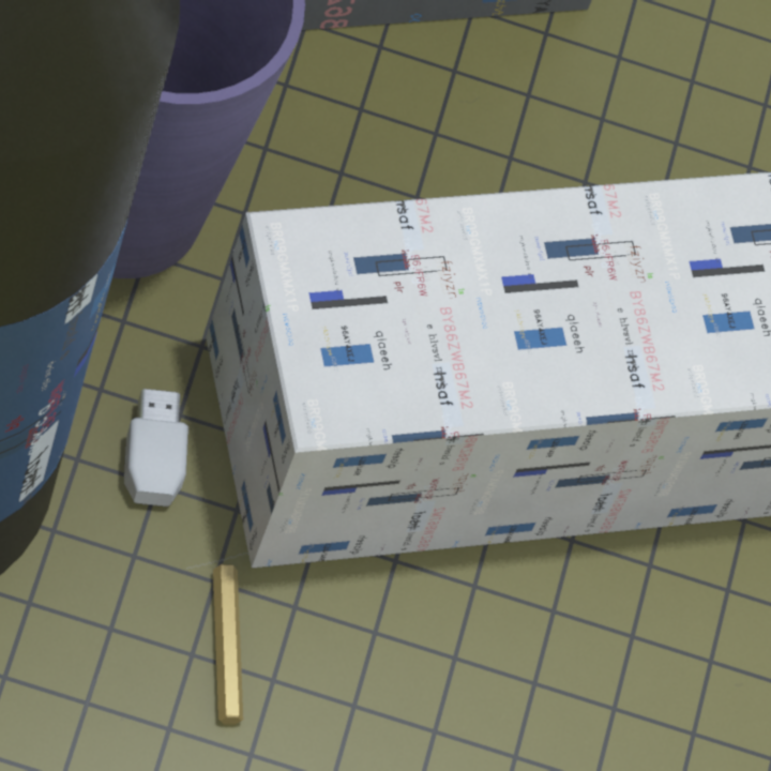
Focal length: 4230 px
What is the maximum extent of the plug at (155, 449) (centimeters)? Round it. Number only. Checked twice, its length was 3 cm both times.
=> 3
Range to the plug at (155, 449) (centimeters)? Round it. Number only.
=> 105
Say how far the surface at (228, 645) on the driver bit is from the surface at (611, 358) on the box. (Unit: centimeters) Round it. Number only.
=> 12
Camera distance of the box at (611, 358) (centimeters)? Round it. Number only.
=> 102
